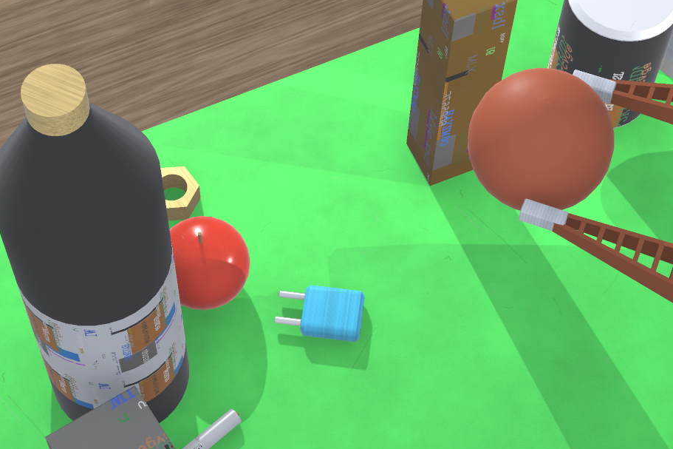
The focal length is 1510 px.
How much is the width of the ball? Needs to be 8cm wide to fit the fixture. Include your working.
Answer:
Distance from the camera ~ 68.3 cm
Edges: (467, 140), (614, 137)
Apparent span = sqrt((614 - 467)**2 + (140 - 137)**2) = 147 px
Real span = distance from the camera * apparent span / focal length = 68.3 * 147 / 1510 = 6.6 cm
